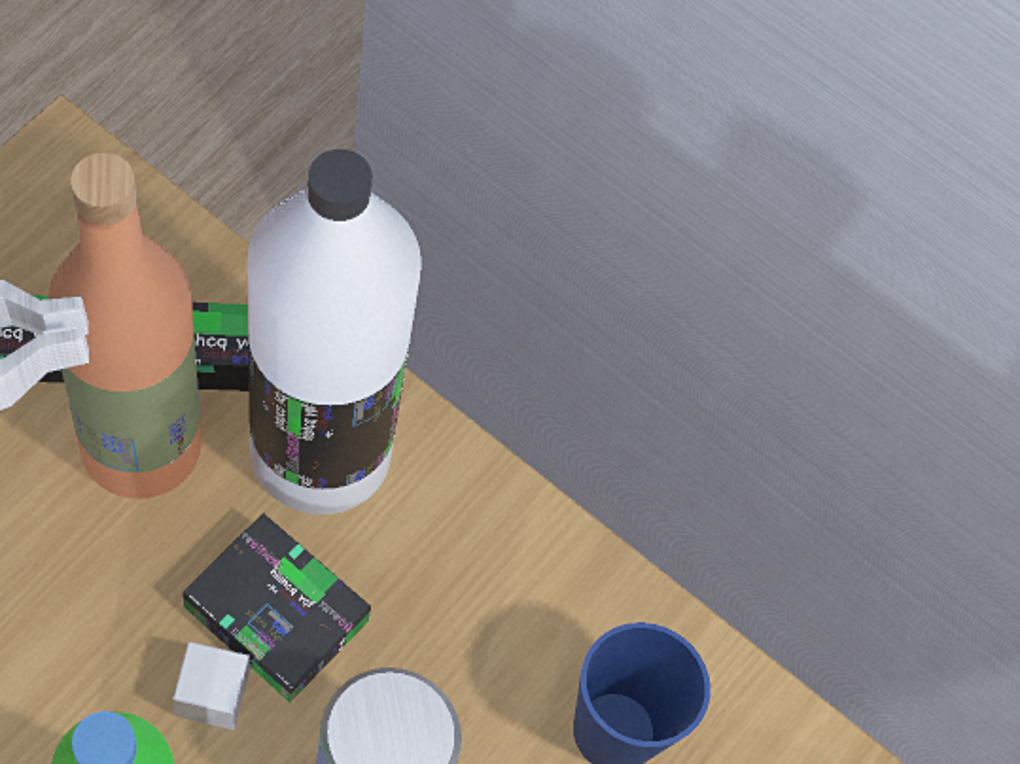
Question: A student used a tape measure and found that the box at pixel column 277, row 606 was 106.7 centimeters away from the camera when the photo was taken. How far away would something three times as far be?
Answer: 320.1 centimeters.

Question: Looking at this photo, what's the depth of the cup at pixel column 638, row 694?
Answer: Approx. 106.1 centimeters.

